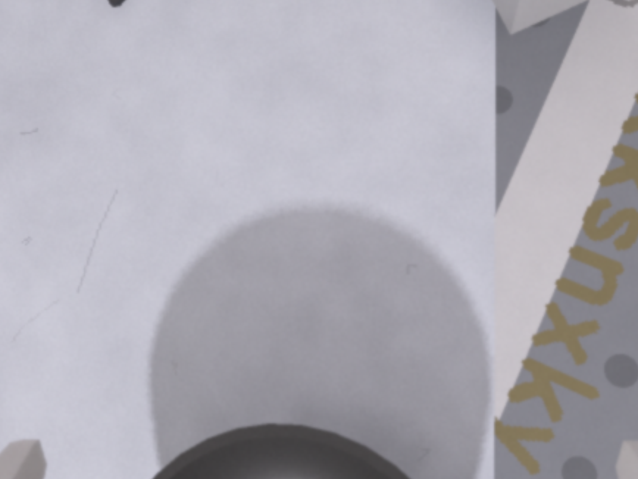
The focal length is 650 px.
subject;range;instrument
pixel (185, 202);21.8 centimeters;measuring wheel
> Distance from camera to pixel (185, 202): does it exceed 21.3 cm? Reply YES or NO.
YES
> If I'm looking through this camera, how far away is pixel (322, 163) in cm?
~21.2 cm
